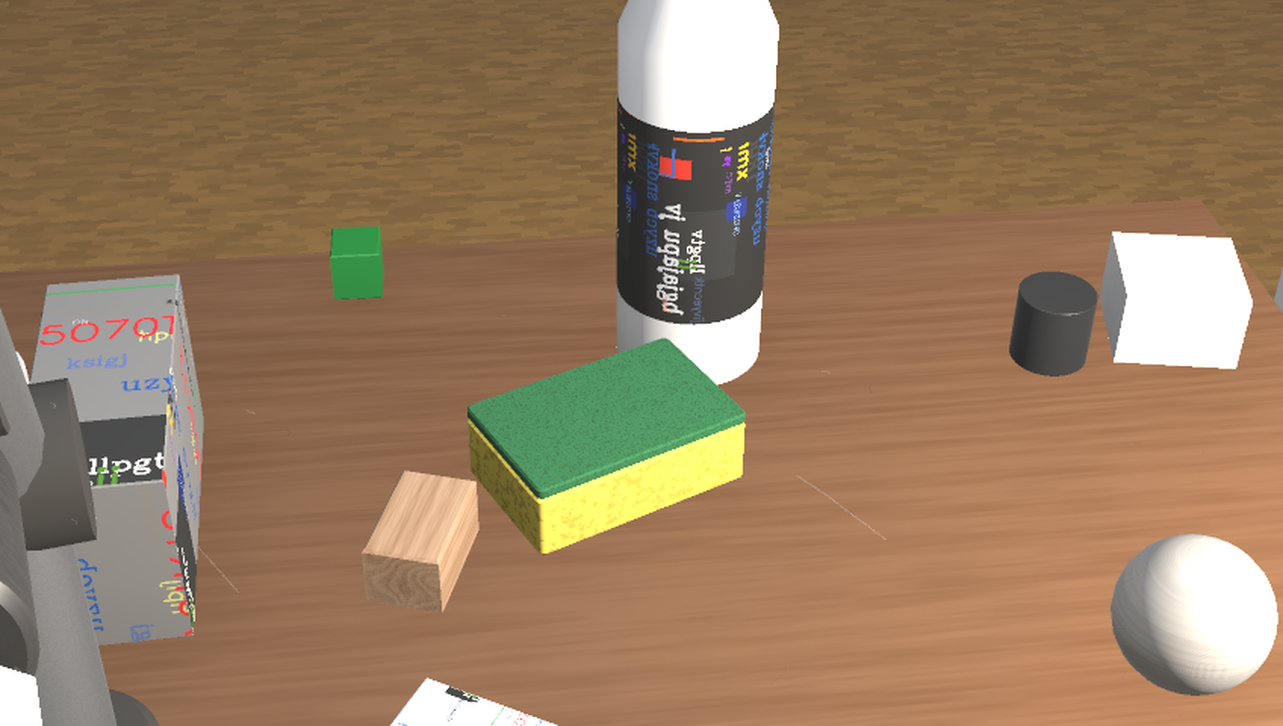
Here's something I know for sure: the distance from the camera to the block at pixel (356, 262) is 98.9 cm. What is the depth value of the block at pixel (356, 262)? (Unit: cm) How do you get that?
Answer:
Distance from the camera = 98.9 cm (given)
Answer: 98.9 cm
